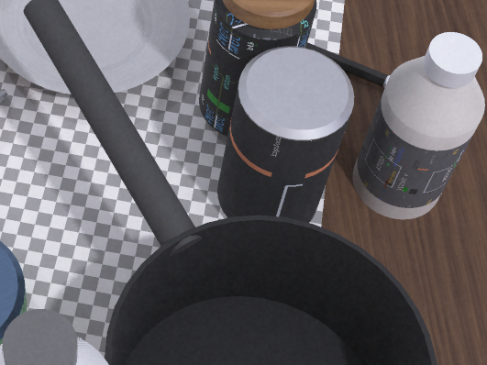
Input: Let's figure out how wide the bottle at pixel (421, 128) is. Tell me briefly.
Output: Around 56 millimeters, I'd say.
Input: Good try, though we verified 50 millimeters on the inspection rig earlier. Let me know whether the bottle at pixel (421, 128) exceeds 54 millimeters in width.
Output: no
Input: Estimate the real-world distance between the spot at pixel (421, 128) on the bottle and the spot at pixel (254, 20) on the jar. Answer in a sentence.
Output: It comes to 102 millimeters.
